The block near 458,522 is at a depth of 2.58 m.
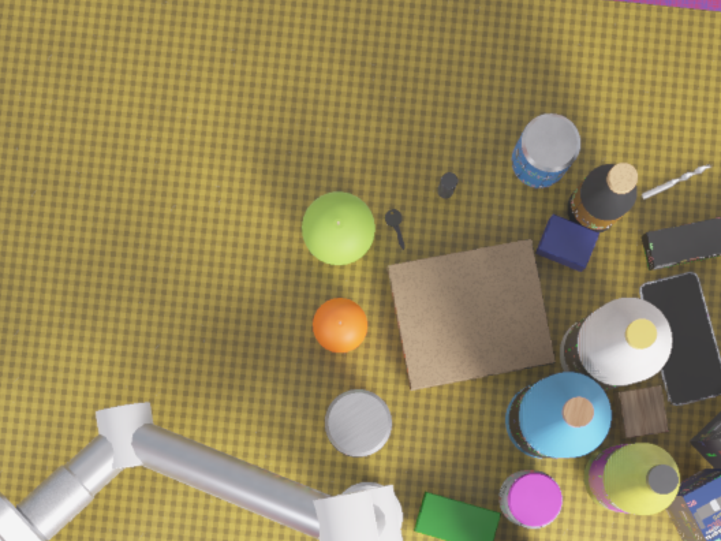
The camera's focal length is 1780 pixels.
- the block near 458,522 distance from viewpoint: 2.58 m.
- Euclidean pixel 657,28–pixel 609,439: 0.63 m.
